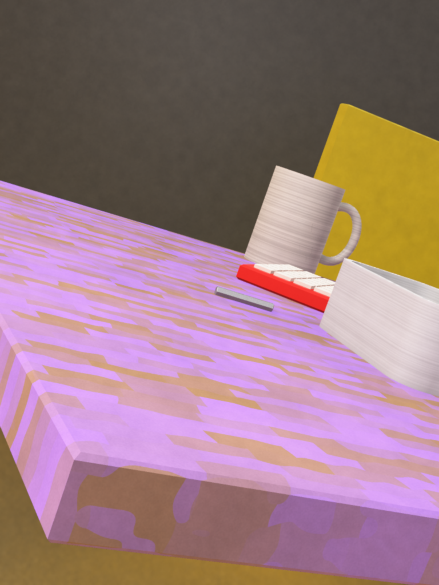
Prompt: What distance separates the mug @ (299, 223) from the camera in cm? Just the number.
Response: 94.2

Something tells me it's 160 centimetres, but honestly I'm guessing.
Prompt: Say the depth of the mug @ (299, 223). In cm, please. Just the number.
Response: 94.2

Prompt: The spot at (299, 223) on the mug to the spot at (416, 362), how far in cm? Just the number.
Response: 40.9

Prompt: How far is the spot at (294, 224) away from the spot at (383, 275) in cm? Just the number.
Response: 26.6

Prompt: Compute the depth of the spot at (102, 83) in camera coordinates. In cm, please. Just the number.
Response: 423.5

